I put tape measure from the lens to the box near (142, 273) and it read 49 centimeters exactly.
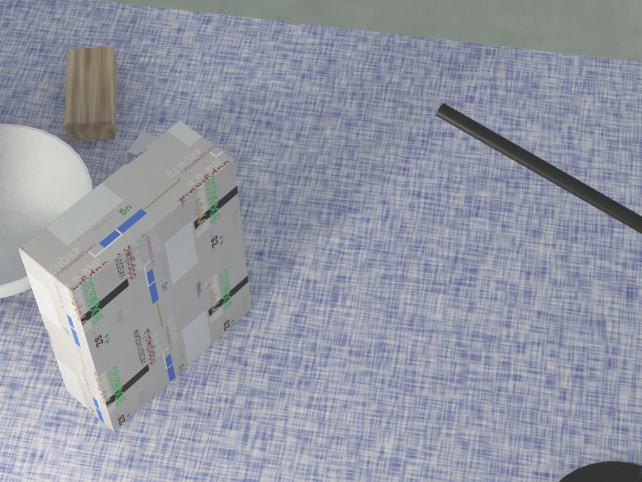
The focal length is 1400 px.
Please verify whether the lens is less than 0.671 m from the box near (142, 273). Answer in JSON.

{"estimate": true}

